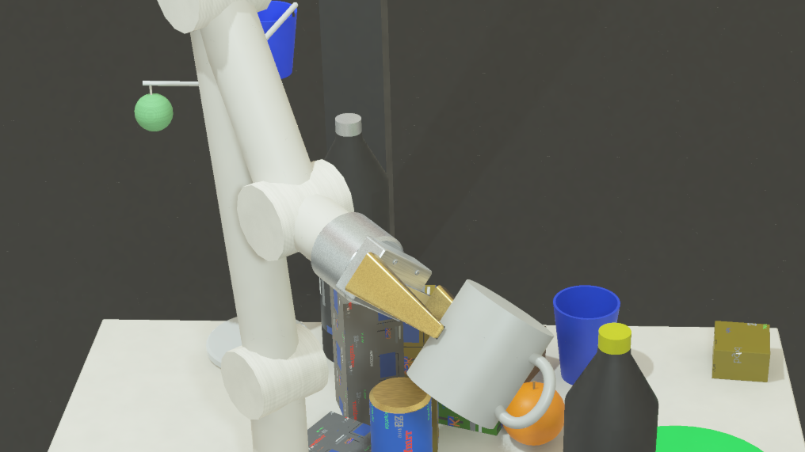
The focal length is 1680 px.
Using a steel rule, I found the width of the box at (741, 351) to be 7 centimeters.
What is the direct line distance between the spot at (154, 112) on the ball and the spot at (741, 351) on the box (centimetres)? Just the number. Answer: 77
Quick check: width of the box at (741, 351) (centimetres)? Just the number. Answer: 7
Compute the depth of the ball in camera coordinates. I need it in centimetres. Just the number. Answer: 196
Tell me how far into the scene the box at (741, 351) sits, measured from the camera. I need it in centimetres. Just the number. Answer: 209
